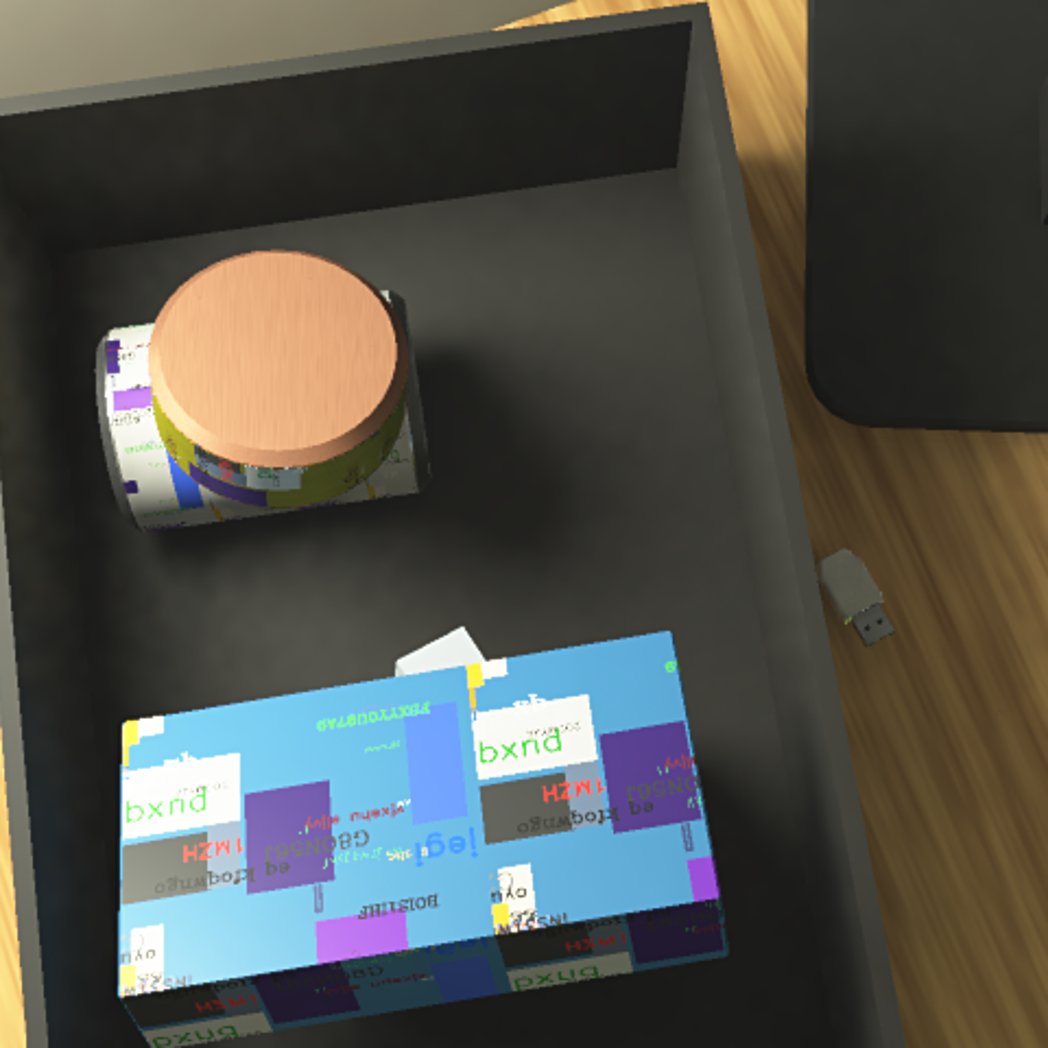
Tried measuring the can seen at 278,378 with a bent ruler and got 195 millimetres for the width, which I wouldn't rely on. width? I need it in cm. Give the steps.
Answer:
Depth ≈ 71.3 cm
Endpoints: (149, 379), (405, 379)
Size in pixels = 405 - 149 = 256 px
Focal length ≈ 2190 px
Actual size = depth * size in pixels / focal length = 71.3 * 256 / 2190 = 8.3 cm
